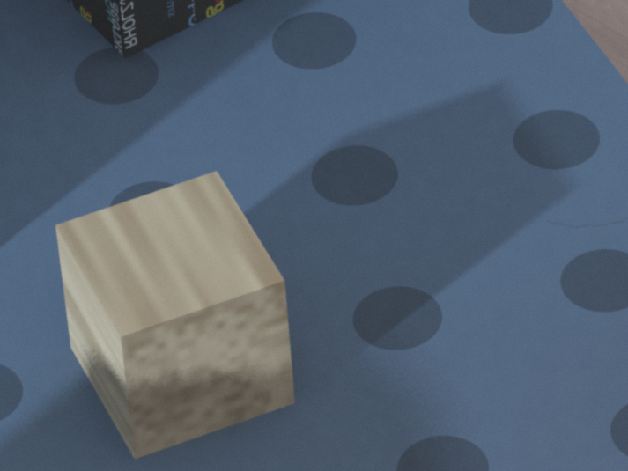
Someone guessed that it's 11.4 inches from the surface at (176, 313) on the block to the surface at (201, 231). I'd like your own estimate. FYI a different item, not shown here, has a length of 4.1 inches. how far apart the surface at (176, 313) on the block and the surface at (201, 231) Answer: Looks like 0.8 inches.
